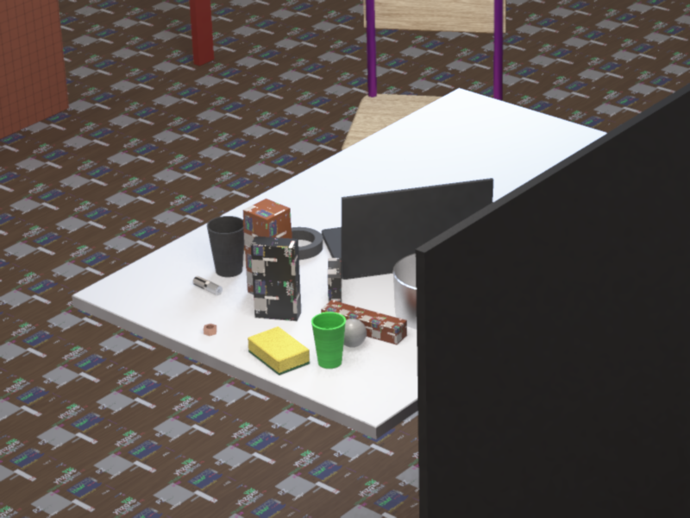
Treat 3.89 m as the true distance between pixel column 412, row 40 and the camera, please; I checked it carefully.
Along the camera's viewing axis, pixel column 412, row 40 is 3.89 m out.
